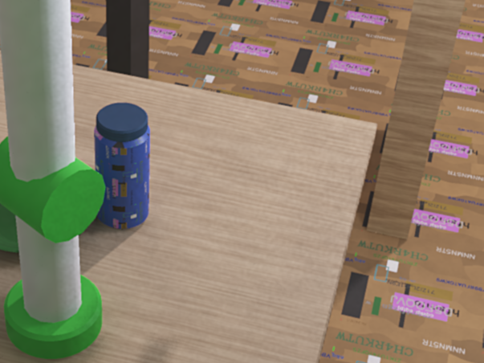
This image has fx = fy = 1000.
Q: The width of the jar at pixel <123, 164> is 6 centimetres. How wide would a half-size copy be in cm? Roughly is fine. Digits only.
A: 3
